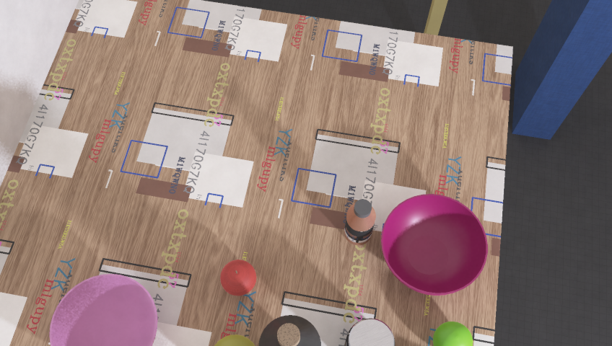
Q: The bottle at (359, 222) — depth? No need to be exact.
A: 45 in
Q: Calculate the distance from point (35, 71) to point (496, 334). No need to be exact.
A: 60 in
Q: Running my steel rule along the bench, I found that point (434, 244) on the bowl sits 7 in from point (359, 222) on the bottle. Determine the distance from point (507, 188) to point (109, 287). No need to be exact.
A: 61 in
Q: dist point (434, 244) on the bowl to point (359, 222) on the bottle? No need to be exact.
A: 7 in
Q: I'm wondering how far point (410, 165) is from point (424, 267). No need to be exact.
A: 8 in
